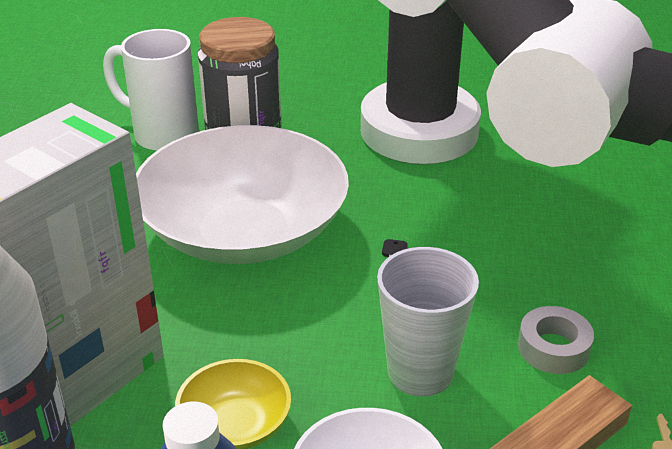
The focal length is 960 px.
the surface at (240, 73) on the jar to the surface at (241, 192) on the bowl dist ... 11.1 centimetres
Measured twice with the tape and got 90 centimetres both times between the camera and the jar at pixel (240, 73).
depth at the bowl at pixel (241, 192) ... 90.4 centimetres
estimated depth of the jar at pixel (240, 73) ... 90 centimetres
